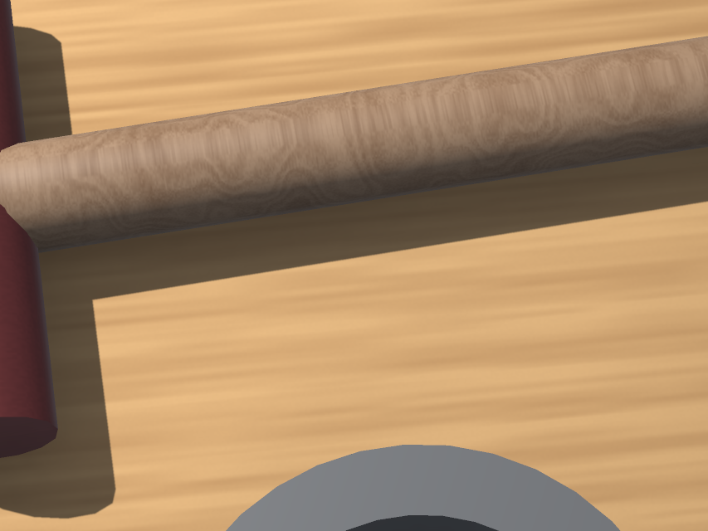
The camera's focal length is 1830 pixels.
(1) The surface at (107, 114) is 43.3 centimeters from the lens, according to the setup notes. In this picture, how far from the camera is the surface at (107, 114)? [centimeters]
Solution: 43.3 centimetres.
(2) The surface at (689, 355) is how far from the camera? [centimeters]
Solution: Roughly 40.8 centimetres.
